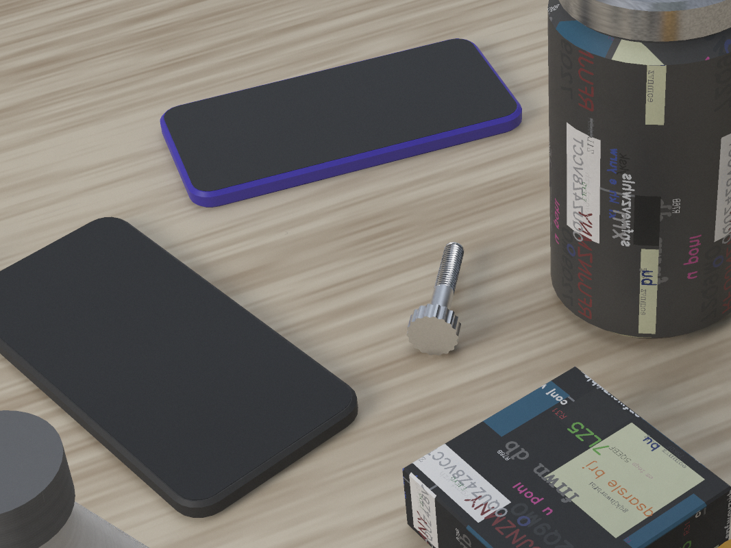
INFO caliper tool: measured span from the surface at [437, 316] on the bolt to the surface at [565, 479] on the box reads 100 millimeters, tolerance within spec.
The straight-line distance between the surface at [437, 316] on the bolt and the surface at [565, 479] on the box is 100 millimeters.
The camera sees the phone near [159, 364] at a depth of 616 millimeters.
